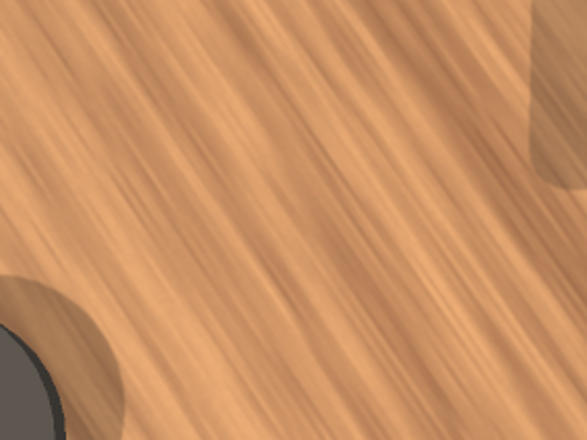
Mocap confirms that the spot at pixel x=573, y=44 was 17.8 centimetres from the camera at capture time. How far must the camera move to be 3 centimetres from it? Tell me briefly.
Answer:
Going by the figure you gave, it's 14.8 centimetres.
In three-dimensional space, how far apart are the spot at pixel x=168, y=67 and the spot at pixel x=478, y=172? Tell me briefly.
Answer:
4.5 centimetres
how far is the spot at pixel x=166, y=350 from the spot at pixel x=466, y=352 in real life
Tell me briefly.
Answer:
4 centimetres
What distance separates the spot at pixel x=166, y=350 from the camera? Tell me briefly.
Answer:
That's 16.6 centimetres.
